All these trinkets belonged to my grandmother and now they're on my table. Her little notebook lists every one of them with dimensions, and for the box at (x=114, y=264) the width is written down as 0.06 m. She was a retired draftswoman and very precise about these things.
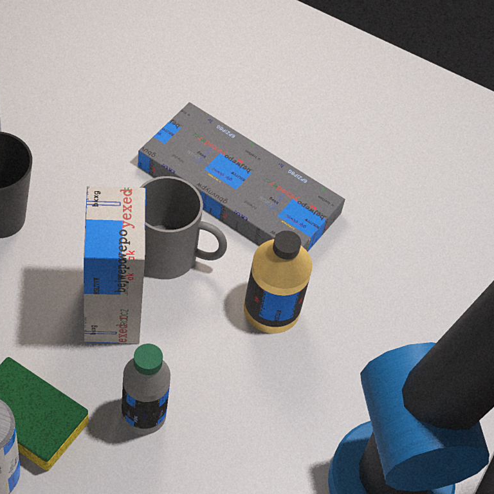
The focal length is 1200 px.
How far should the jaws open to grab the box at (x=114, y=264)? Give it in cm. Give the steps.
Real size = 6.0 cm (from the question)
There's nothing to calculate: the width is 6.0 cm.
